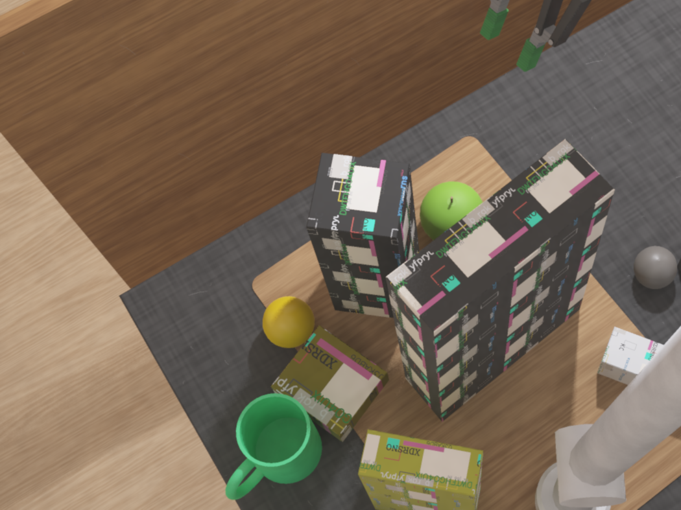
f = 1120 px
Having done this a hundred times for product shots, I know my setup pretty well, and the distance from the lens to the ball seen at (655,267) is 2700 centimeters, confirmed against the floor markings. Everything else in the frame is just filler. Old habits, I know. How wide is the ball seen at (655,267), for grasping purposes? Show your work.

2700 centimeters can't be right, so I'll go by the picture.
Distance ~ 109.9 cm
Edge pixels: (633, 267), (676, 267)
Size in pixels = 676 - 633 = 43 px
Actual size = distance * size in pixels / focal length = 109.9 * 43 / 1120 = 4.2 cm
